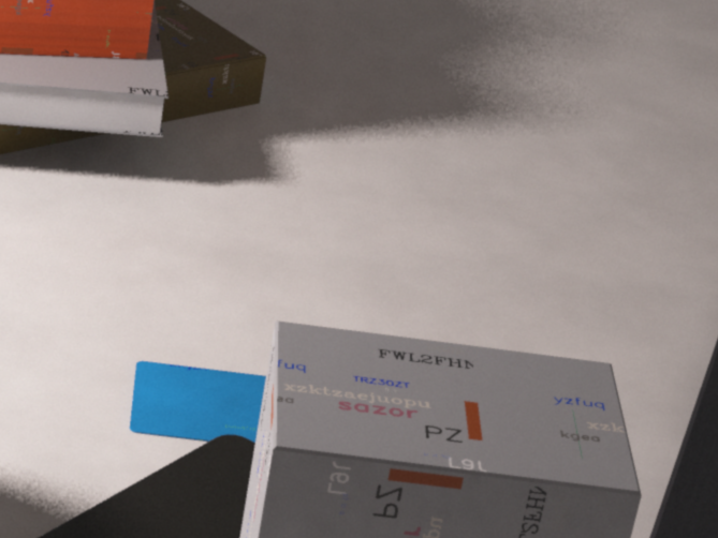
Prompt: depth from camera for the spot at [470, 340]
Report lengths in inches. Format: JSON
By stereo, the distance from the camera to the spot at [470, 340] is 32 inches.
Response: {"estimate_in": 32}

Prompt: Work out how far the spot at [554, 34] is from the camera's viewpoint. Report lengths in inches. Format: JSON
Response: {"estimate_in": 42.2}

